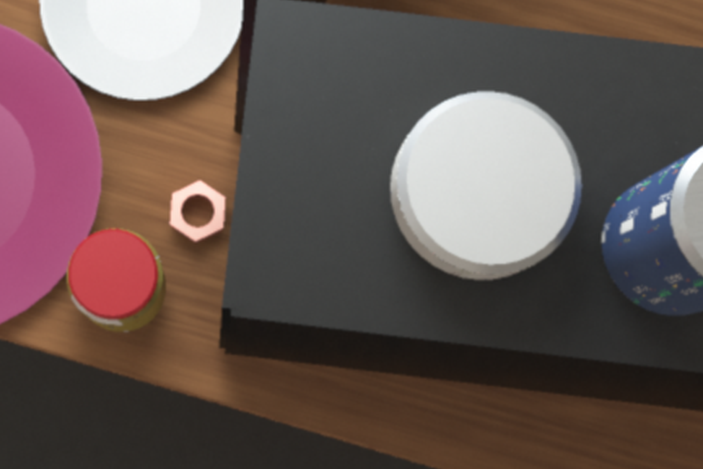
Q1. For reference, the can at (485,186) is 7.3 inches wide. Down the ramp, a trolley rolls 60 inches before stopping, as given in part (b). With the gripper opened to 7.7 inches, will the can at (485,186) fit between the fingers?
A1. yes

